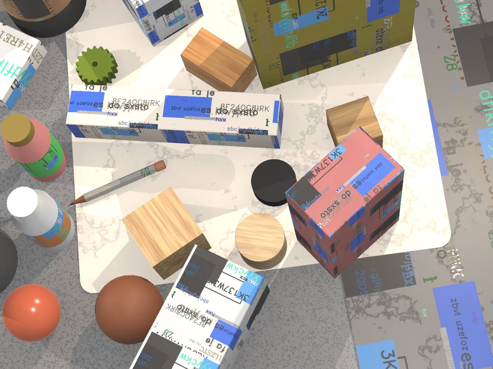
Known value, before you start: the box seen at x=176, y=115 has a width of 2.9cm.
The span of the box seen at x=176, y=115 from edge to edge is 2.9cm.
